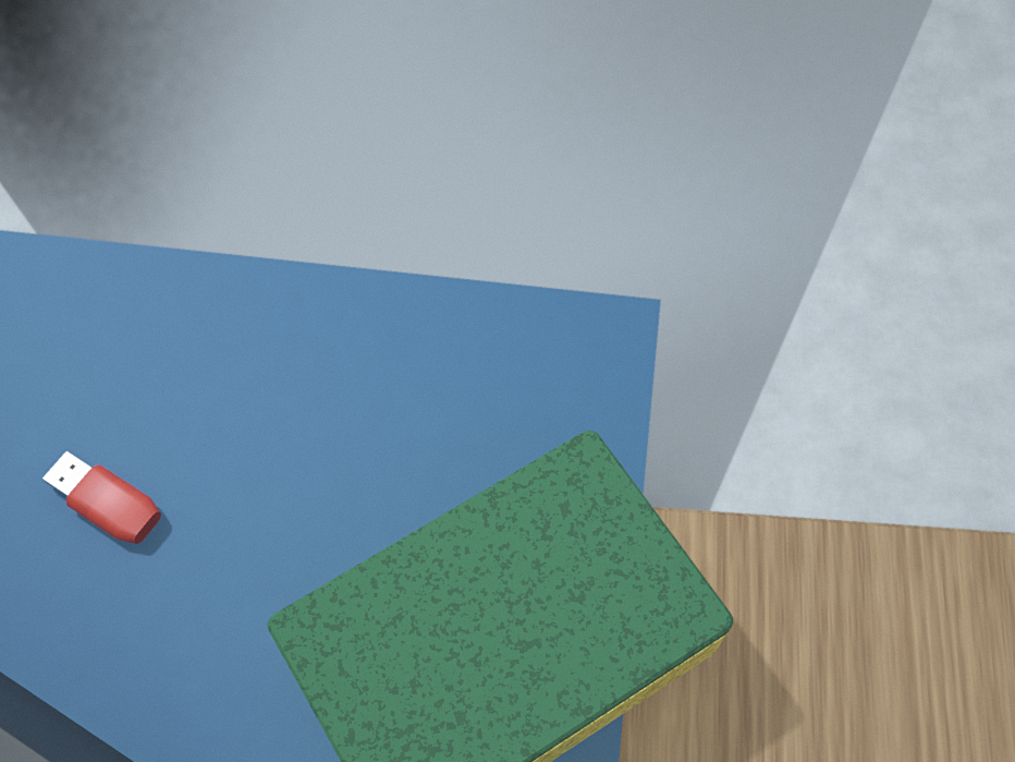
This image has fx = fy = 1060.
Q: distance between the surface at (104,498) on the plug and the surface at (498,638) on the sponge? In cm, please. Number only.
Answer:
14.2
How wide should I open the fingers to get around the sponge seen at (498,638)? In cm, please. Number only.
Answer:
7.6
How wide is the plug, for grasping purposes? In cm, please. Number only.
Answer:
1.7
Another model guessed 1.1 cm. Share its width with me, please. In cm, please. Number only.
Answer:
1.7
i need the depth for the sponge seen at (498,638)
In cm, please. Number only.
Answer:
29.8
